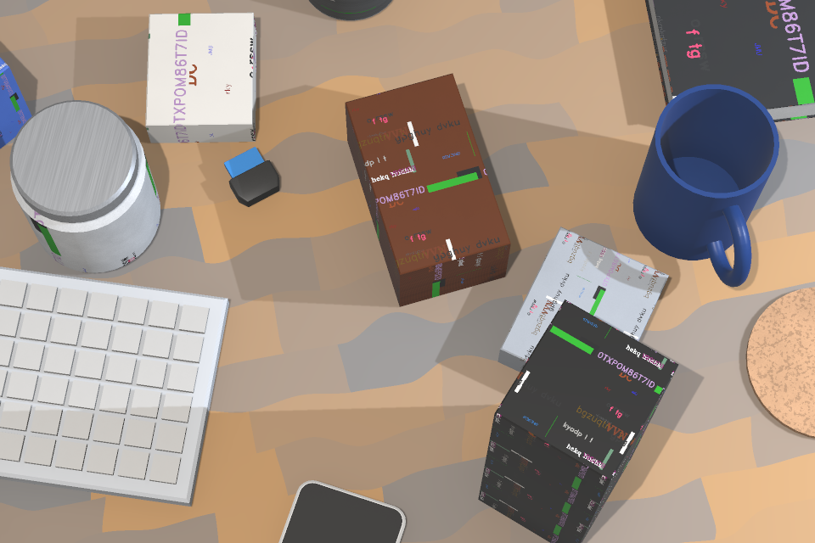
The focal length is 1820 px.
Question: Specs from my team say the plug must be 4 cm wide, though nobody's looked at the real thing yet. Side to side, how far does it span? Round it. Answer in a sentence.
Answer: It measures about 3 cm.

